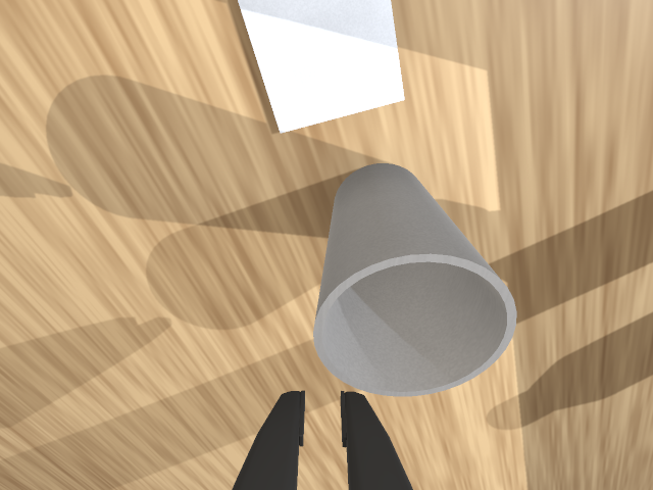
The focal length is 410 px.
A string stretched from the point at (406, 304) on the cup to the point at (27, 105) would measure 0.2 meters.
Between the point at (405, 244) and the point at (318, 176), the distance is 0.09 meters.
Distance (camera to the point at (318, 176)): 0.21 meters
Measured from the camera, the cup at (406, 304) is 0.19 meters away.
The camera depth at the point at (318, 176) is 0.21 meters.
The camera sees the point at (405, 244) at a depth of 0.13 meters.
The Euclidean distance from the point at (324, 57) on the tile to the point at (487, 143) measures 0.09 meters.
